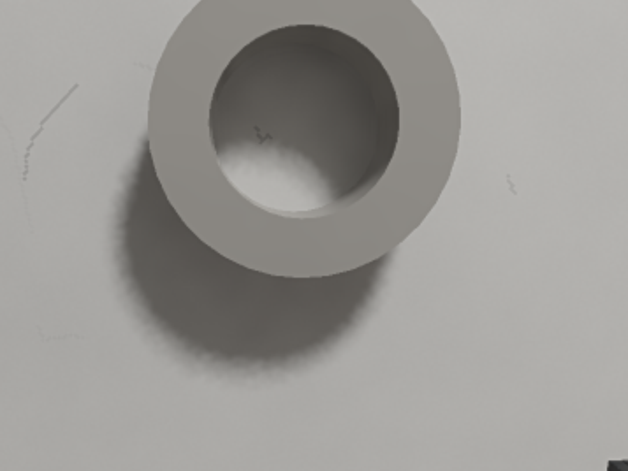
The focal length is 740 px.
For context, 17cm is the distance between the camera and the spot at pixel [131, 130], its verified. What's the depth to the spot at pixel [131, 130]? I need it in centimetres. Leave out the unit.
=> 17
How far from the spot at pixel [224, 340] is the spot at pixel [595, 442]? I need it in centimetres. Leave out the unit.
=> 9.5
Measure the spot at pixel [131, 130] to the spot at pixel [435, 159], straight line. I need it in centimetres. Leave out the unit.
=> 7
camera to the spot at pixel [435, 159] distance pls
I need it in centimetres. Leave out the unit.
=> 15.5
